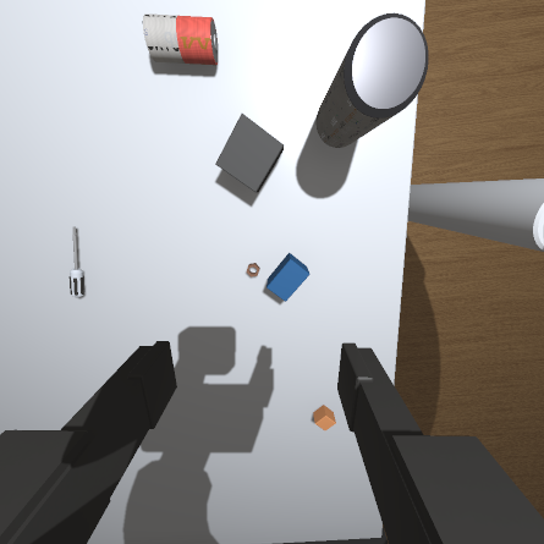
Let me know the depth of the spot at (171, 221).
13 inches.
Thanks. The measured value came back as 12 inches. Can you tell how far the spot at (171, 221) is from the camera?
12 inches.
